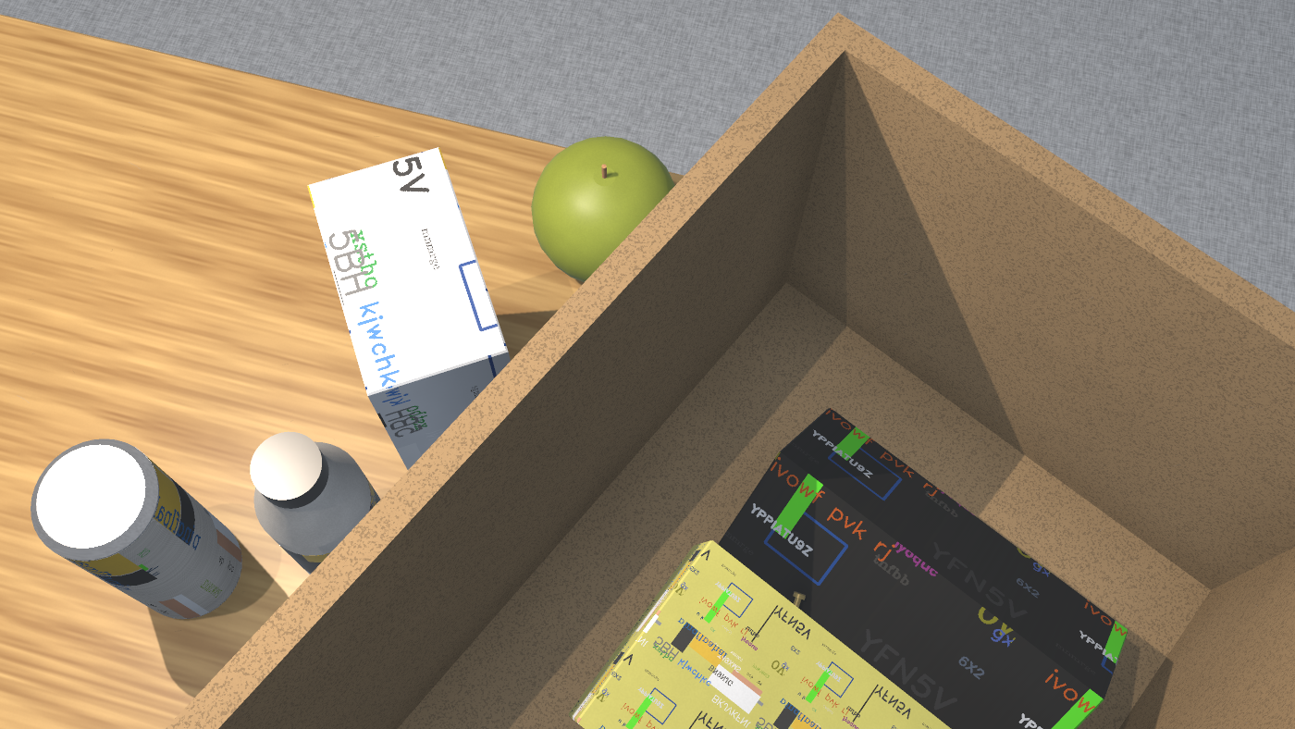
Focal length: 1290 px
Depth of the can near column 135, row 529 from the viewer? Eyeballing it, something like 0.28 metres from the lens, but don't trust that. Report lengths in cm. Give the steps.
Actual size ≈ 5.4 cm
Opposite edges: (107, 583), (169, 476)
Apparent size = √((169 - 107)² + (583 - 476)²) = 124 px
Depth = focal length · actual size / apparent size = 1290 · 5.4 / 124 = 56.2 cm
